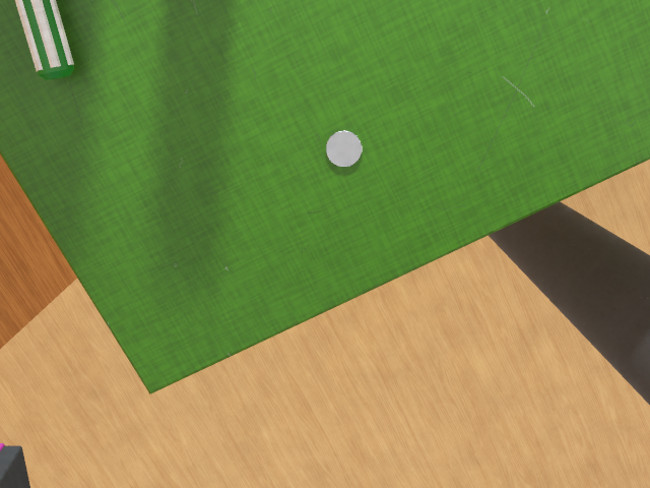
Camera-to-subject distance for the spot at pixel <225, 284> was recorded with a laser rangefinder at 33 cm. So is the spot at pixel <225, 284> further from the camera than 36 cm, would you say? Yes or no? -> no
